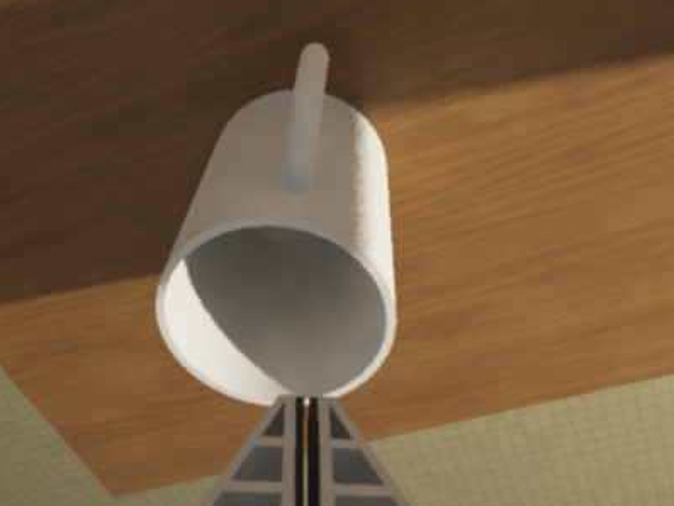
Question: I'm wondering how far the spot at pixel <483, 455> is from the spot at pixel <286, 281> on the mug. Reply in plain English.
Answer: Measured point to point, the spot at pixel <286, 281> on the mug and the spot at pixel <483, 455> are 152.9 cm apart.

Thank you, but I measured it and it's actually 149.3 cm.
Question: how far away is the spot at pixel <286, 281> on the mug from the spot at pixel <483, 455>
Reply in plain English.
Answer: Going straight from the spot at pixel <286, 281> on the mug to the spot at pixel <483, 455> covers 149.3 cm.

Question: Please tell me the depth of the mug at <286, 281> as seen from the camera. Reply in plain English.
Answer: The distance from the camera to the mug at <286, 281> is 31.1 cm.

